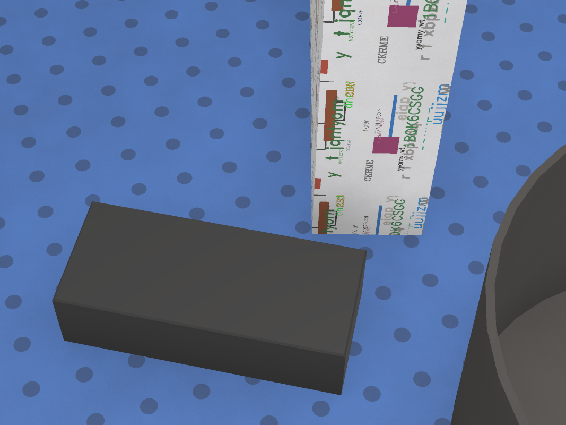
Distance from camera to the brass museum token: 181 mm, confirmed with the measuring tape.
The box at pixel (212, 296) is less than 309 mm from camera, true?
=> no
